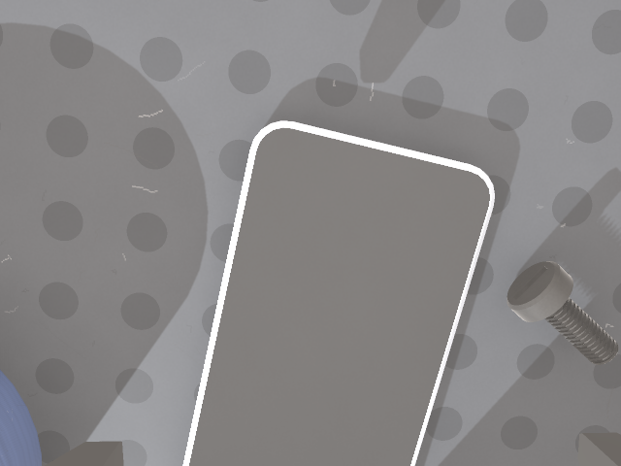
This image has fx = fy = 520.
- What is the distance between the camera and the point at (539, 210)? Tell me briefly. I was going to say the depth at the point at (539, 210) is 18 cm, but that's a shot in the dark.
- 16.2 cm.
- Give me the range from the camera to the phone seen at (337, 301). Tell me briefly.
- The depth is 15.8 cm.
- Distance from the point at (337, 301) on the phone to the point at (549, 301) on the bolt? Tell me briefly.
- I get 6.1 cm.
